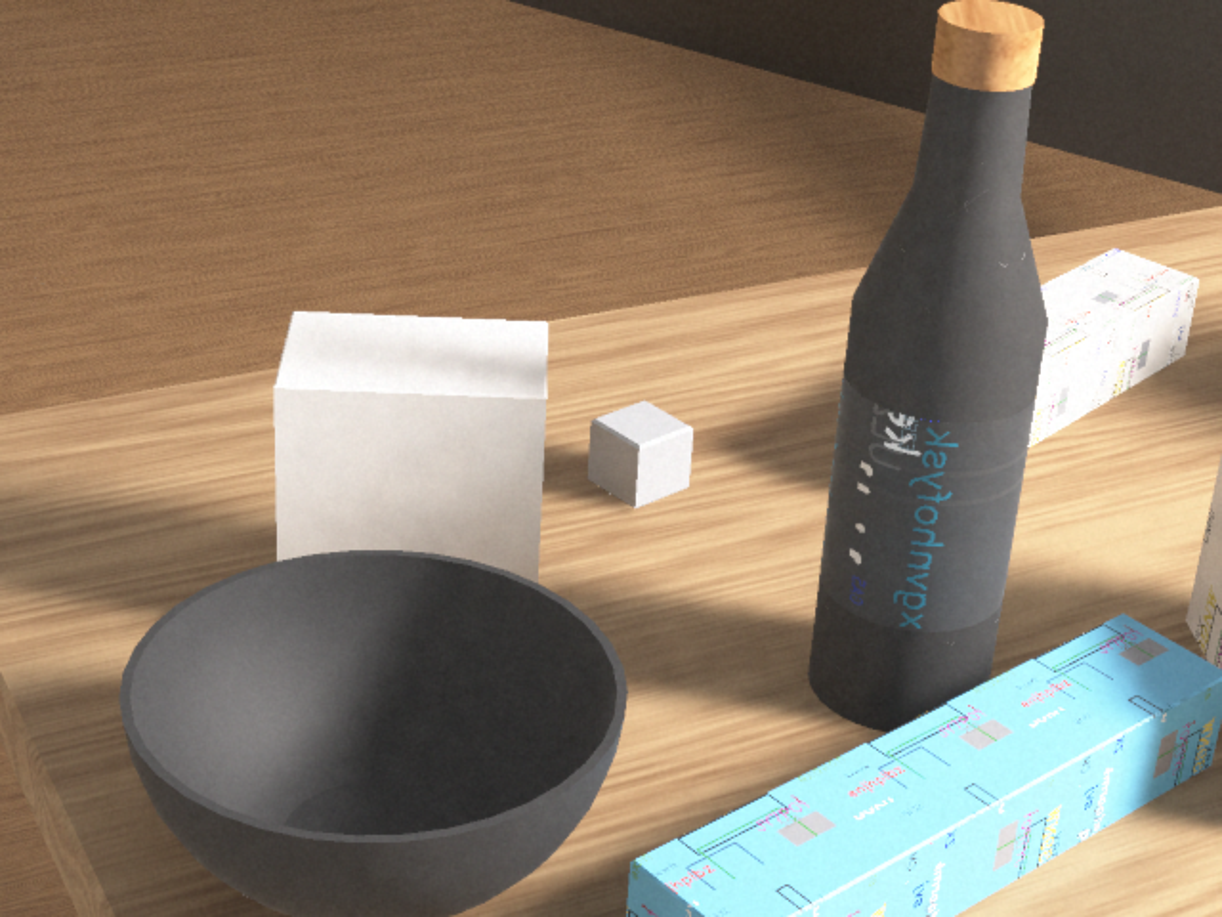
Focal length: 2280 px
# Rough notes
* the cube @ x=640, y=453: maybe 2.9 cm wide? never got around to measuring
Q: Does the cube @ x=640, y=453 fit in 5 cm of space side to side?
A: yes
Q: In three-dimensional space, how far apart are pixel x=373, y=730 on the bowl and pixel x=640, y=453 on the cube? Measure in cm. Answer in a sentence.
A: A straight line from pixel x=373, y=730 on the bowl to pixel x=640, y=453 on the cube would be 18.1 cm long.
